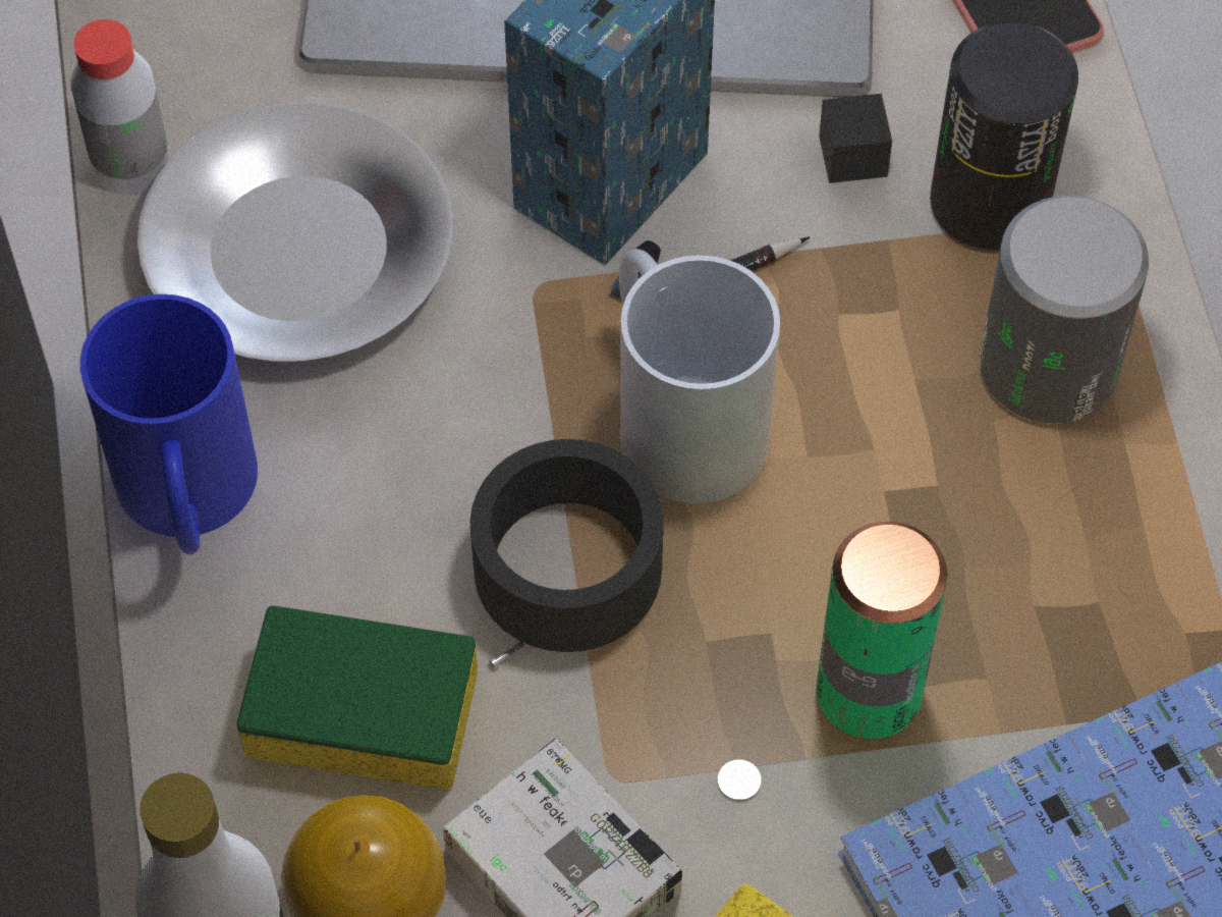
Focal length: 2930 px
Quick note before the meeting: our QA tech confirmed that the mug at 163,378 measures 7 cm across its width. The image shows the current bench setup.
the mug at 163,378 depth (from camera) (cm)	145
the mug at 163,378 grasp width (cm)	7
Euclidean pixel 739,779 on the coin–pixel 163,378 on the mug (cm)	35
